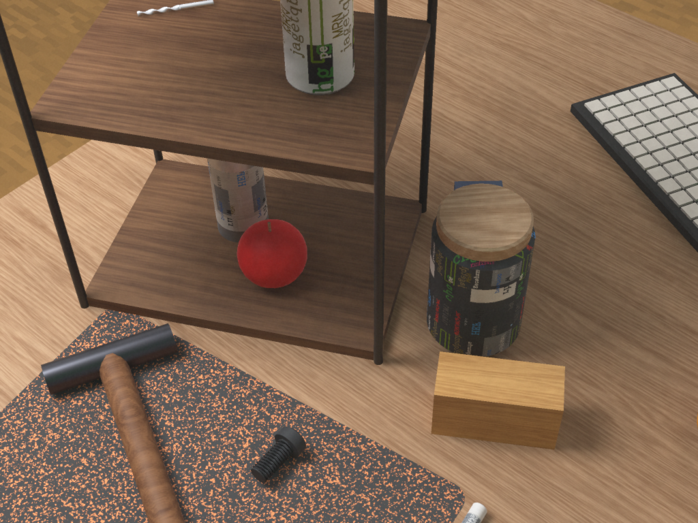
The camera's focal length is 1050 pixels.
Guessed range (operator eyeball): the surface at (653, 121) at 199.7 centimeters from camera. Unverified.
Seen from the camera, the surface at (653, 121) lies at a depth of 108.3 centimeters.
